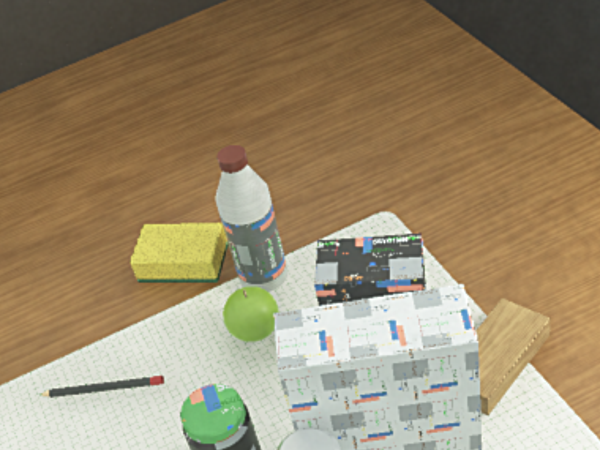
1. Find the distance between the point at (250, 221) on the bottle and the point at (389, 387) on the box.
0.304m
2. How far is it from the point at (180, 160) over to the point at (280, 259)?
0.291m
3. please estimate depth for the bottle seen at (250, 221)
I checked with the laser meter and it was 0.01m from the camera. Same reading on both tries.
That 0.01m doesn't fit this picture. I'd estimate 0.989m.
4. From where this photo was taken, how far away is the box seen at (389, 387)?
0.745m
